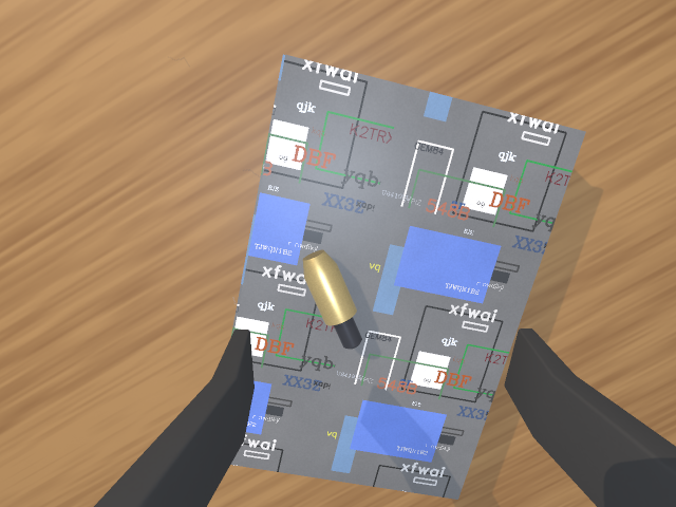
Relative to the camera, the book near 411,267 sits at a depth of 17.5 cm.
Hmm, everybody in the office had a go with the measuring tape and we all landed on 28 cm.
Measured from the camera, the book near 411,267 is 28 cm away.
